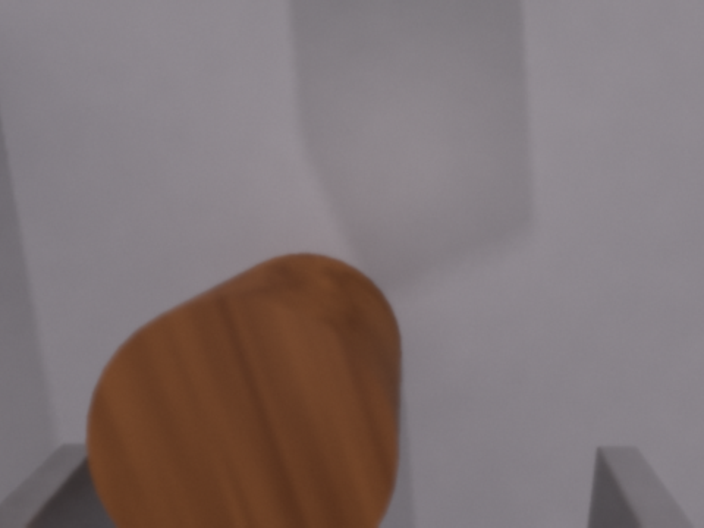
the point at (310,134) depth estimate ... 10cm
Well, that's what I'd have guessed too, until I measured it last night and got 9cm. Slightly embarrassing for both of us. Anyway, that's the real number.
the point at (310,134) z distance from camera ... 9cm
